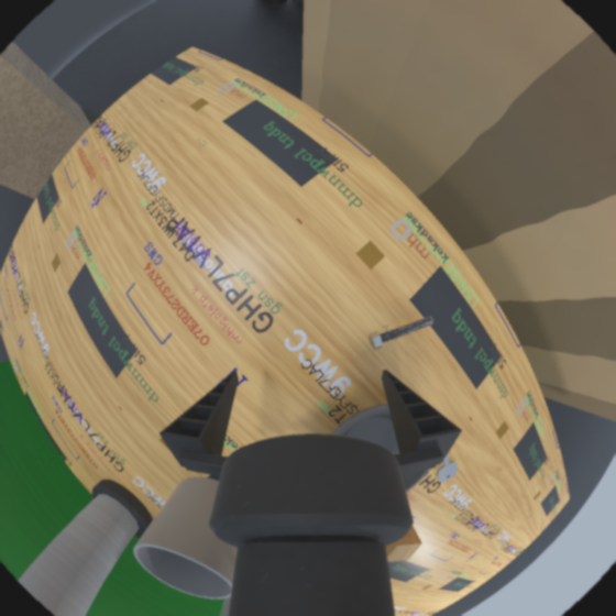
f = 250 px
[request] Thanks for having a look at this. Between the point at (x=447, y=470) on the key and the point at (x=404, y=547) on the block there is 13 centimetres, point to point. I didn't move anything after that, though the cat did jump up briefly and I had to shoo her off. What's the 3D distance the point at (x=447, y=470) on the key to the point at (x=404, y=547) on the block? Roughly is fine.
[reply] 13 centimetres.
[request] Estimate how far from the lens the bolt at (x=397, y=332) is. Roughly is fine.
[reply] 24 centimetres.
